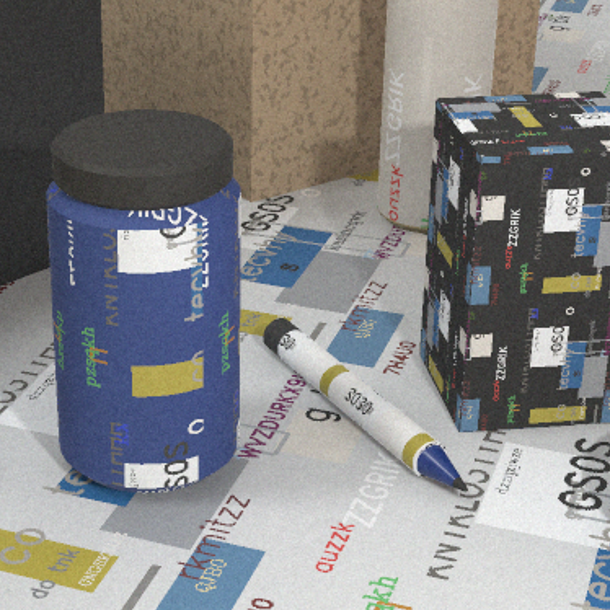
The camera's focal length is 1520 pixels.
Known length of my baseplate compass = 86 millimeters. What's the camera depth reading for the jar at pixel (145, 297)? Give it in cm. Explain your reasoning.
Actual size ~ 13.8 cm
Edges: (143, 110), (143, 491)
Apparent size = 491 - 110 = 381 px
Depth = focal length * actual size / apparent size = 1520 * 13.8 / 381 = 55.1 cm
